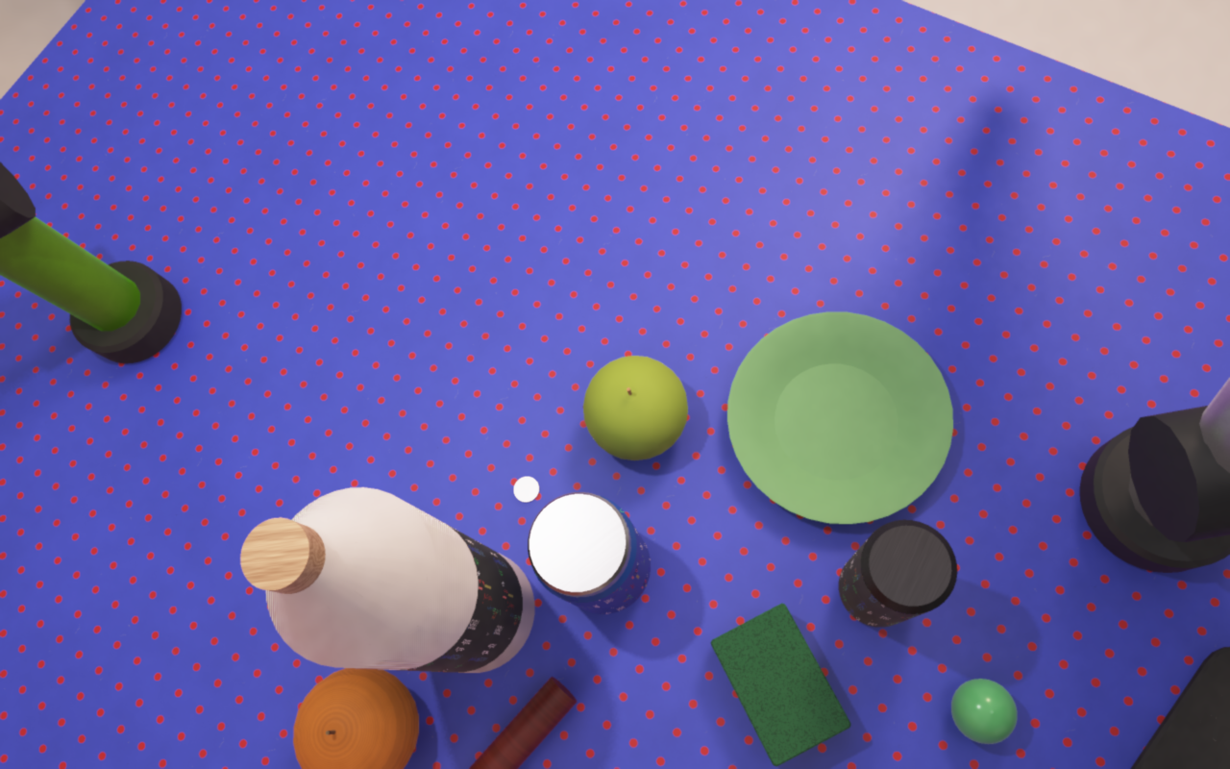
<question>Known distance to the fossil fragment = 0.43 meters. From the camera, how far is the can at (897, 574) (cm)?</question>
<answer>Approximately 51.8 centimeters.</answer>
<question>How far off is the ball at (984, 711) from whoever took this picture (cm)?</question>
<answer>Approximately 57.7 centimeters.</answer>
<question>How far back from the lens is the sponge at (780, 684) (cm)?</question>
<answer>Approximately 59.8 centimeters.</answer>
